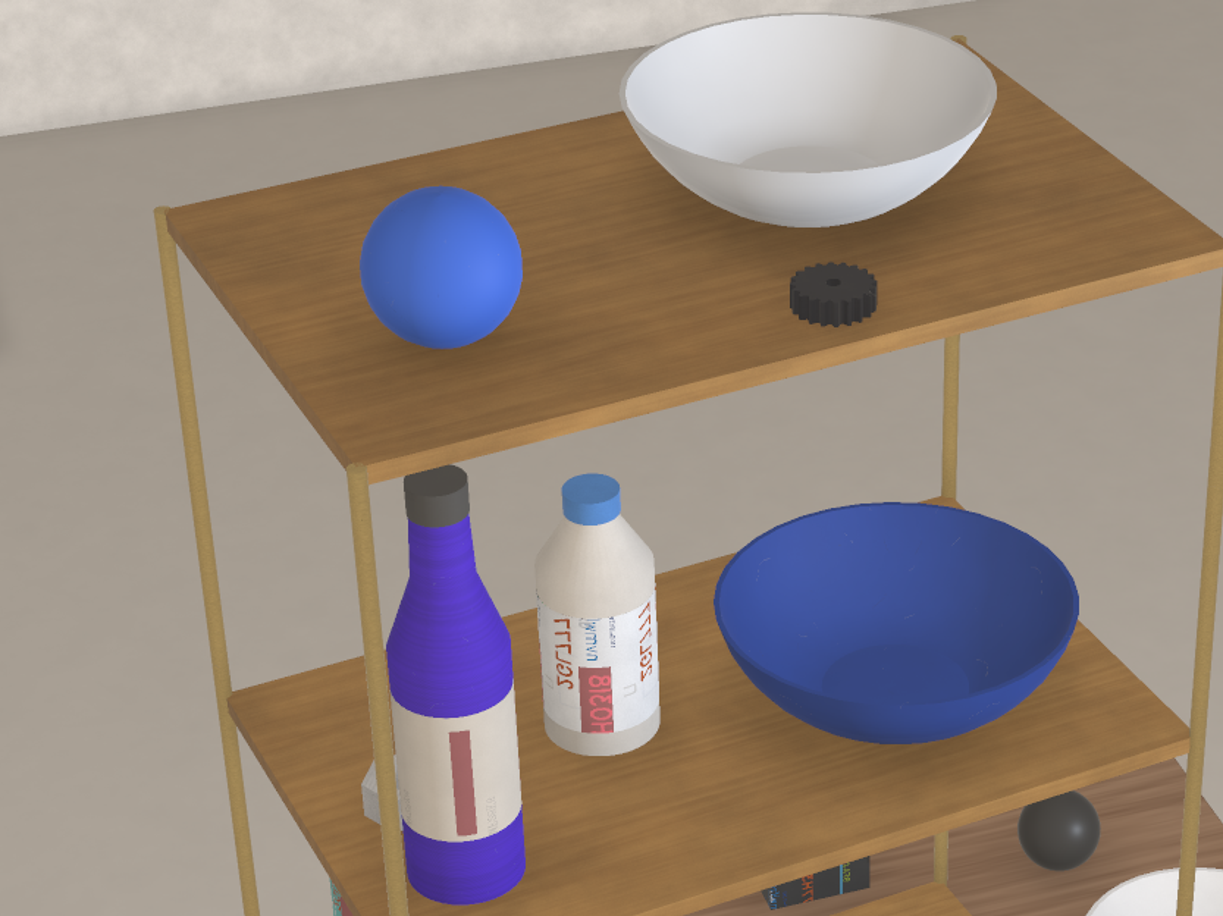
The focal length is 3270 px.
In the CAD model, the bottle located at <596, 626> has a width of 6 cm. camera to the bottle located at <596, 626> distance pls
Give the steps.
Physical size = 6.0 cm (your figure)
Opposite edges: (538, 617), (655, 612)
Size in the image = √((655 − 538)² + (617 − 612)²) = 117 px
Depth = focal length × physical size ÷ size in the image = 3270 × 6.0 ÷ 117 = 167.7 cm
